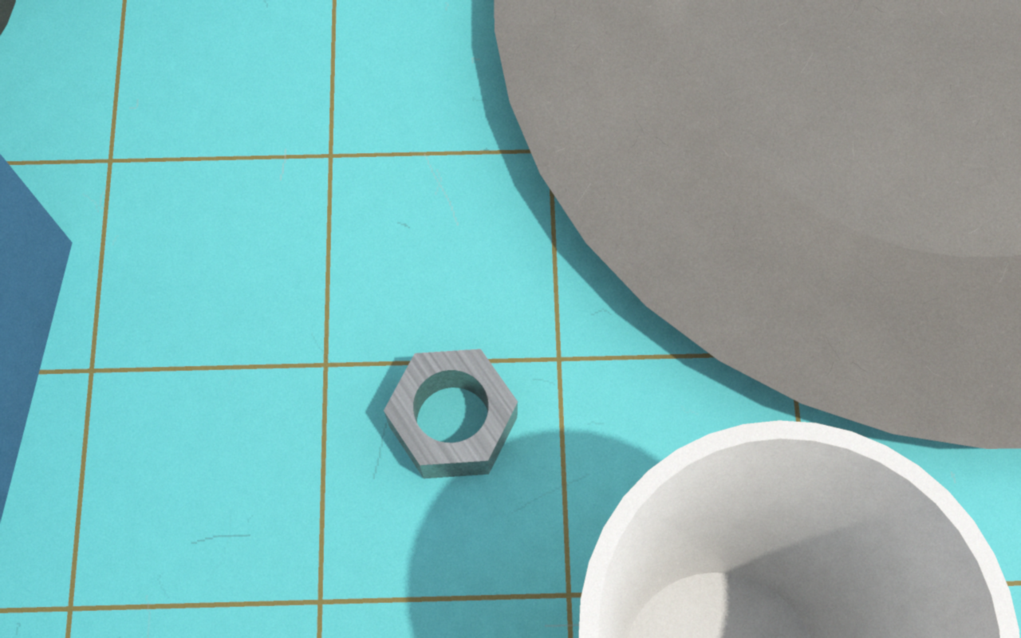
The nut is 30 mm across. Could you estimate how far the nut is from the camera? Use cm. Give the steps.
Real size ≈ 3.0 cm (as stated)
Opposite edges: (386, 418), (517, 409)
Apparent size = √((517 − 386)² + (418 − 409)²) = 131 px
Focal length ≈ 1270 px
Depth = focal length × real size / apparent size = 1270 × 3.0 / 131 = 29.1 cm
